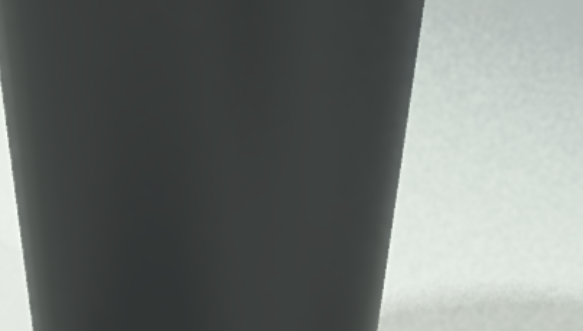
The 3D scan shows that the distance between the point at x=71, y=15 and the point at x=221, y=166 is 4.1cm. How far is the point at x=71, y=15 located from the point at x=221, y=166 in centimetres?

4.1 cm

